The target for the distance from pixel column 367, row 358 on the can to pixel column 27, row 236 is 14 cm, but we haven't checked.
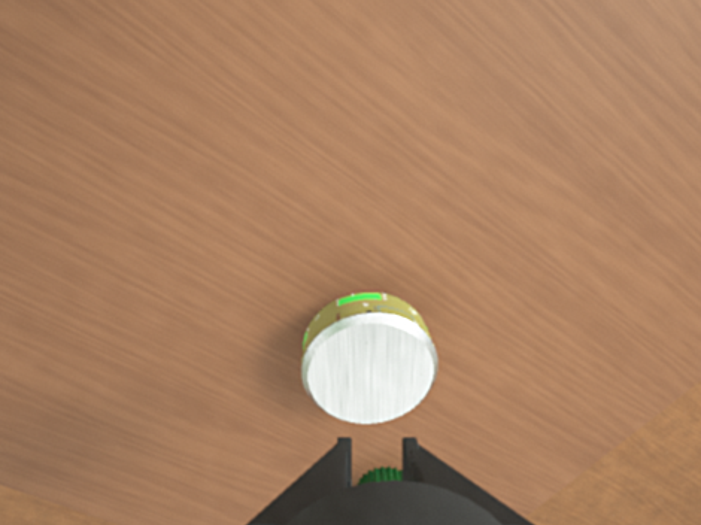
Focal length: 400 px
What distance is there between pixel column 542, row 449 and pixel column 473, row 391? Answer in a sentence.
Taking depth into account, pixel column 542, row 449 and pixel column 473, row 391 are 9.3 cm apart.

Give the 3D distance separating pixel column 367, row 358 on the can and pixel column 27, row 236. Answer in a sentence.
The direct distance between pixel column 367, row 358 on the can and pixel column 27, row 236 works out to 21.1 cm.

